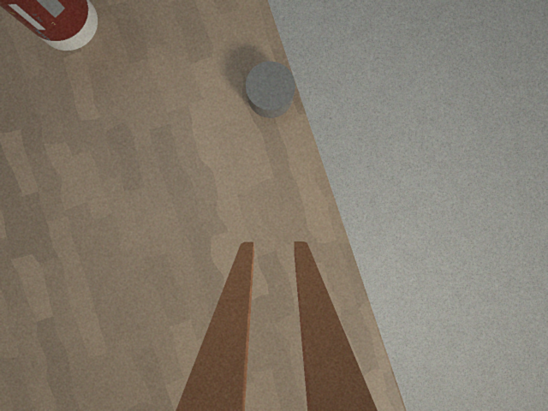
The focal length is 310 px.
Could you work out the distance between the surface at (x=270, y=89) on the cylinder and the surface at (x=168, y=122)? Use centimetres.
~9.8 cm
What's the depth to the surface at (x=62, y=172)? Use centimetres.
The depth is 27.9 cm.
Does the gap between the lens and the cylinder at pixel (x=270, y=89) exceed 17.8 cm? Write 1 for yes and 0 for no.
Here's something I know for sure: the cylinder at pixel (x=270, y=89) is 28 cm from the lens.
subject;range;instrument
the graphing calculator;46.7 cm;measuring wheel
1.
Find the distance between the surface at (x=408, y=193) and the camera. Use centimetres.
It's 123.8 cm away.
